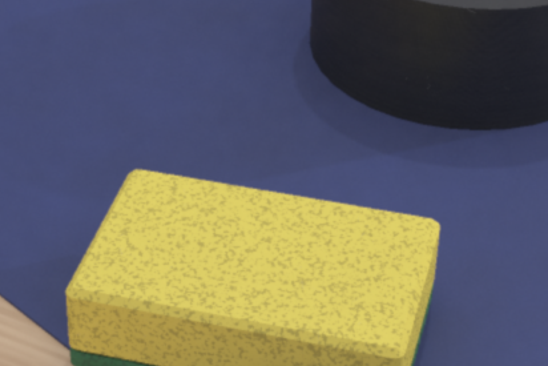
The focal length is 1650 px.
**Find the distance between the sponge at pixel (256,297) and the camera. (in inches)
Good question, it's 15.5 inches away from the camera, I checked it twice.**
15.5 inches

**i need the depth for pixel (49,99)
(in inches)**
19.9 inches

